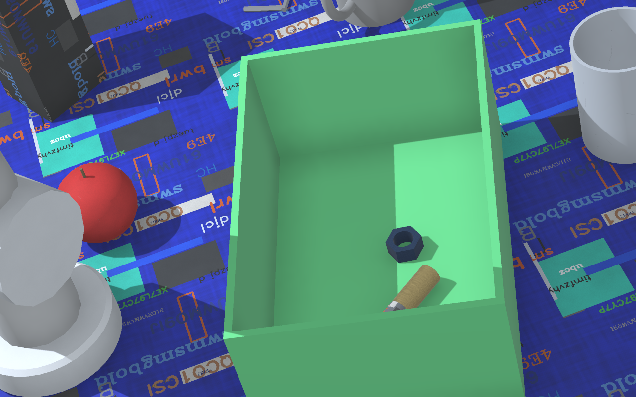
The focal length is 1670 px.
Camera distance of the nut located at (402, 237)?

1.36 m

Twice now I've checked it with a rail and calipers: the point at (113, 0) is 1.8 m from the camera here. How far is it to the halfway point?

0.9 m

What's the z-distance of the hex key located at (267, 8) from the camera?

1.73 m

